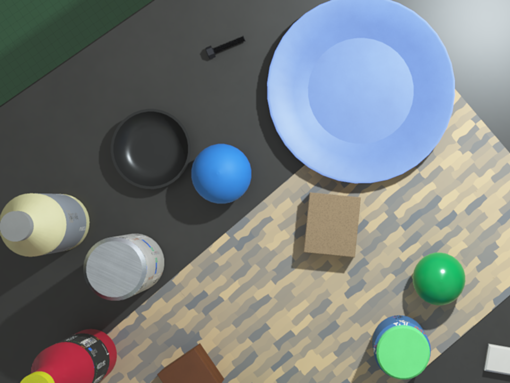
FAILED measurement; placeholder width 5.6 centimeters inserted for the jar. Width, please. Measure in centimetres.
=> 5.9
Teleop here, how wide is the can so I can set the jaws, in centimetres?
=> 6.4
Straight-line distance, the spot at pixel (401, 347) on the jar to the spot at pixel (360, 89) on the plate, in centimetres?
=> 29.9
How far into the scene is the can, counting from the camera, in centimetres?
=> 114
